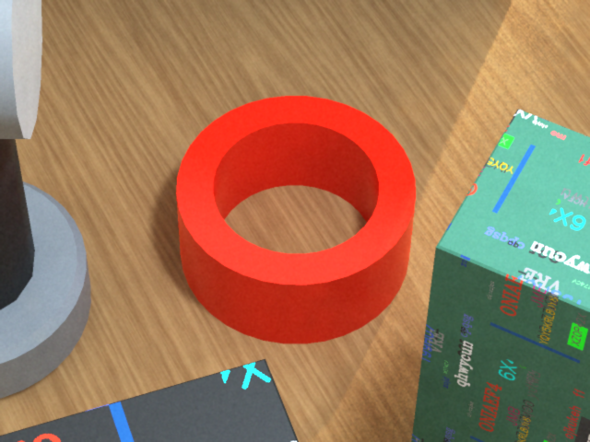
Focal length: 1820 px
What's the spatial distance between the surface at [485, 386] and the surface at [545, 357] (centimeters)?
3.9

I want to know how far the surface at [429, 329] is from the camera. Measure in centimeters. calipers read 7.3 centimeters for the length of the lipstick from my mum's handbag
65.1

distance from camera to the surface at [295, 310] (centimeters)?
81.5

